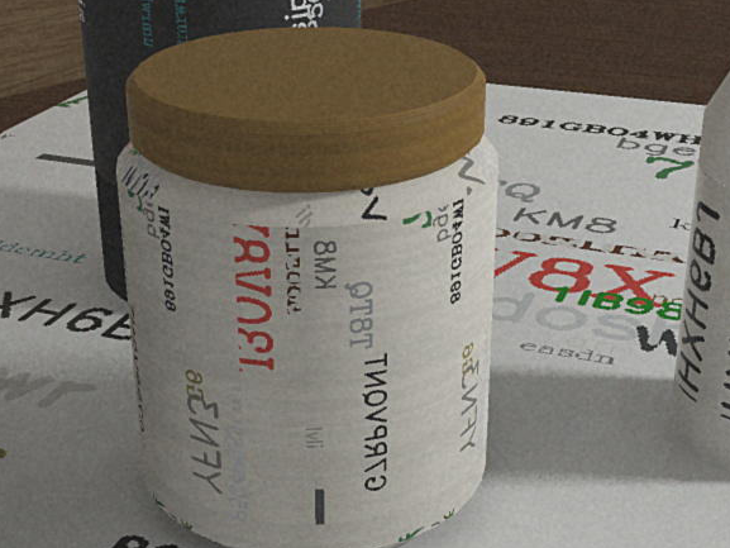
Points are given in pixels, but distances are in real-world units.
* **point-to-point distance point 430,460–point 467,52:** 3472 mm
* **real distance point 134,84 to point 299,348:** 67 mm
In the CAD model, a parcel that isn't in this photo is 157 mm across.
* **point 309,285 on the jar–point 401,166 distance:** 30 mm
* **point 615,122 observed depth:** 584 mm
